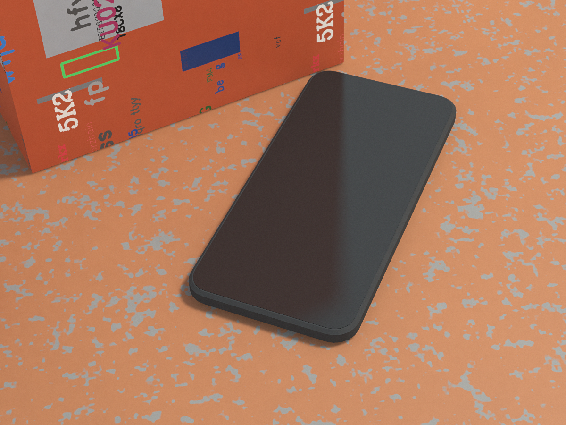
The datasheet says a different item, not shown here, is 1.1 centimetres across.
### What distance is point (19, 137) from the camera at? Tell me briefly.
Depth: 54.4 centimetres.

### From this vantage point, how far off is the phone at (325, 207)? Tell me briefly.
51.6 centimetres or so.

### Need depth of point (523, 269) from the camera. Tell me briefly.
Depth: 49.8 centimetres.

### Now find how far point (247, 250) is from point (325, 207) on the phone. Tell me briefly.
approx 4.3 centimetres

